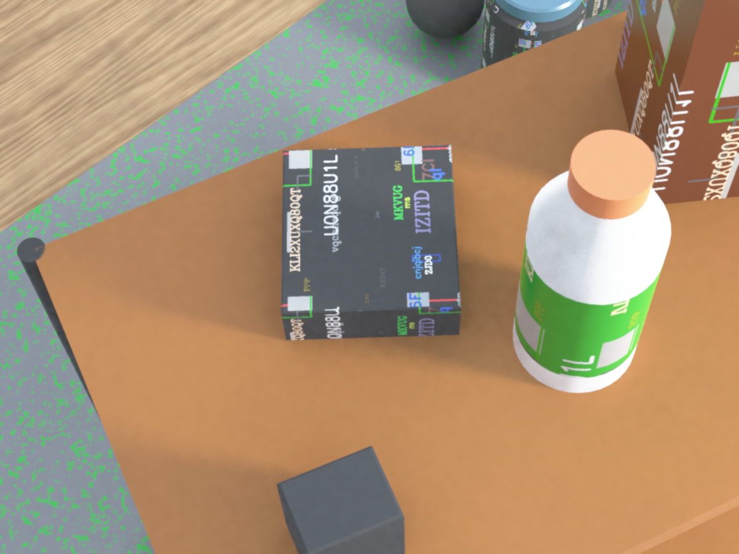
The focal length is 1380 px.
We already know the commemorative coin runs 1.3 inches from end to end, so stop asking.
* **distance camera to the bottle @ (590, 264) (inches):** 19.9
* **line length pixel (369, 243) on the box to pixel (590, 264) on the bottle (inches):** 5
